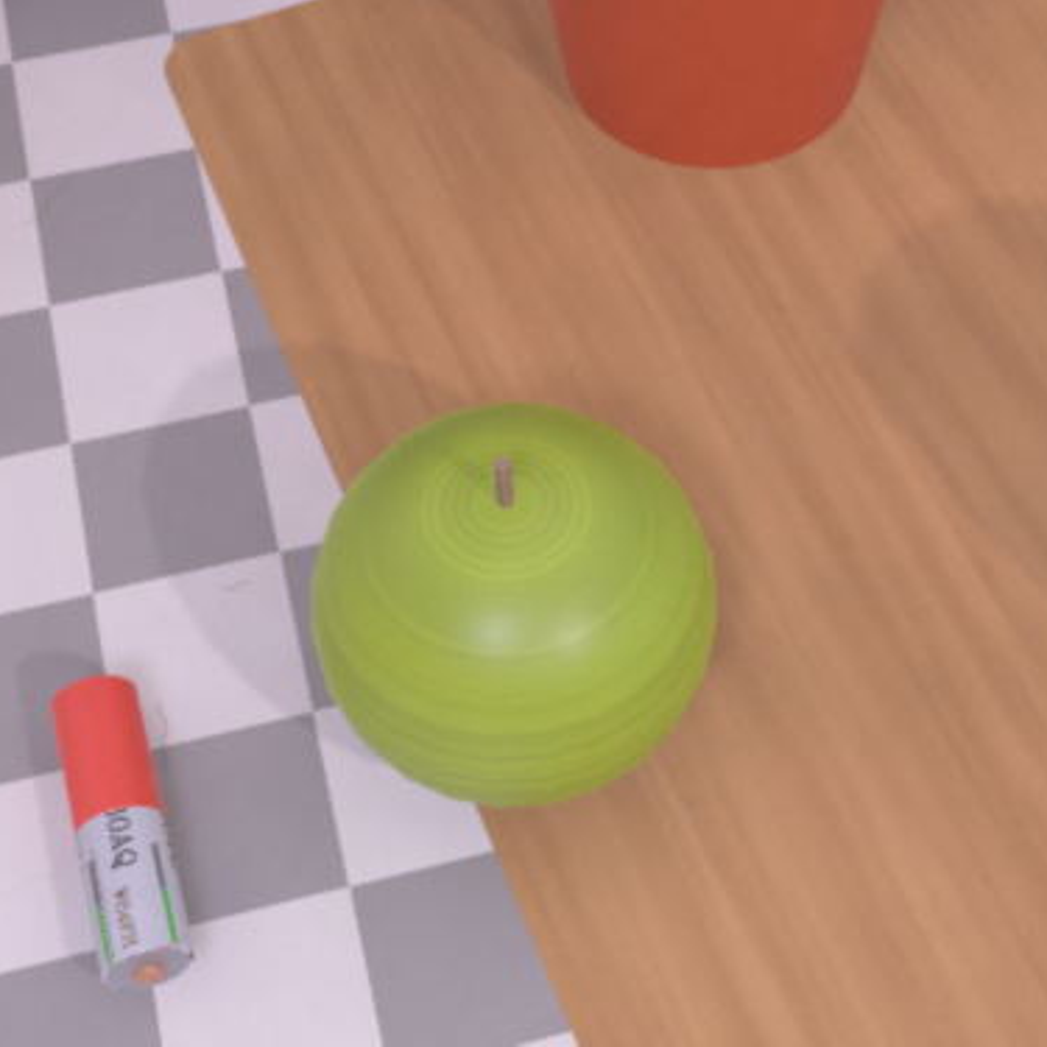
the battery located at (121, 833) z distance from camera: 37.4 cm
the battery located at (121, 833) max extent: 5.2 cm
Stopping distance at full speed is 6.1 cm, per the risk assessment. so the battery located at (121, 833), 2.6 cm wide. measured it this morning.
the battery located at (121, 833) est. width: 2.6 cm
